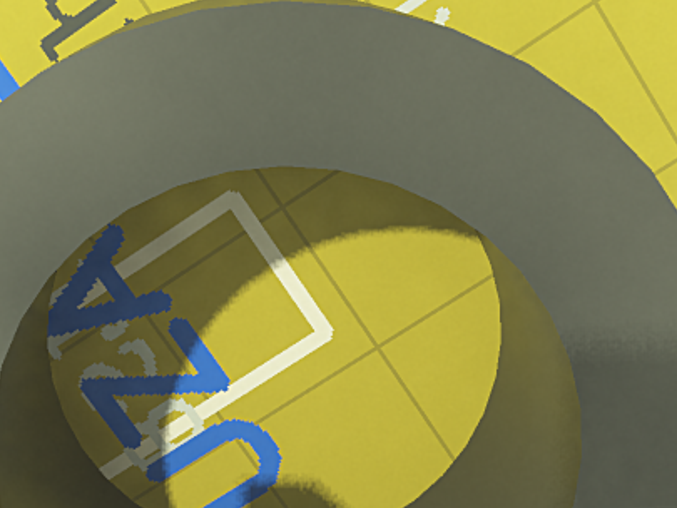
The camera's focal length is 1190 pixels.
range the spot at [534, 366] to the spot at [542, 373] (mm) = 5
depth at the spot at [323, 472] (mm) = 205
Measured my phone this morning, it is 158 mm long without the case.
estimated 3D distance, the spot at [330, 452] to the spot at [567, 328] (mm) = 66
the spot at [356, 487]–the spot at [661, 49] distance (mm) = 87
